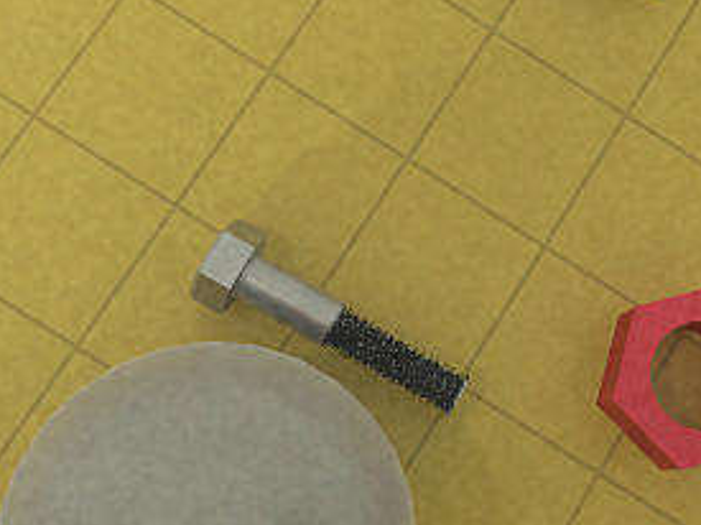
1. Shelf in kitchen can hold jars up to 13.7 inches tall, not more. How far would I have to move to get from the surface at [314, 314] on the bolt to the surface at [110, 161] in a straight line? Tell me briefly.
1.7 inches
